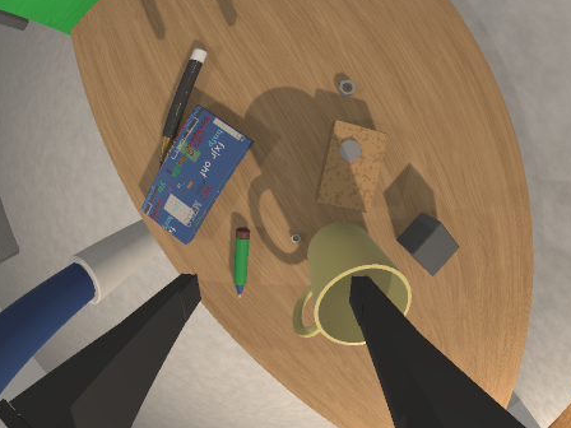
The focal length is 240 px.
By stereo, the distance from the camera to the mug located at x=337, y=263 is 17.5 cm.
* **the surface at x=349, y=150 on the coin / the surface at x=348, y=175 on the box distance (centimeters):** 2.3
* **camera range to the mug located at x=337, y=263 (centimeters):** 17.5
